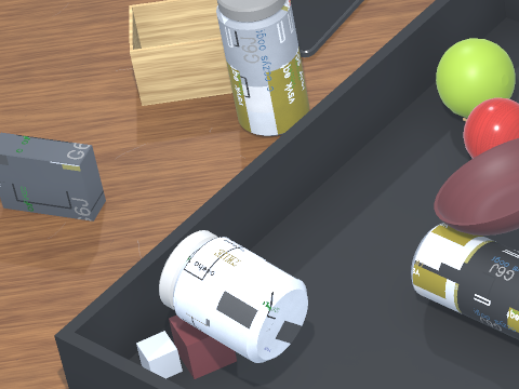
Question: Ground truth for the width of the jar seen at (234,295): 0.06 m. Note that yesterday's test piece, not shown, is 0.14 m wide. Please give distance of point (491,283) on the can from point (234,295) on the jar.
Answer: around 0.17 m

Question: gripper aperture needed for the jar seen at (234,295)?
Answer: 0.06 m

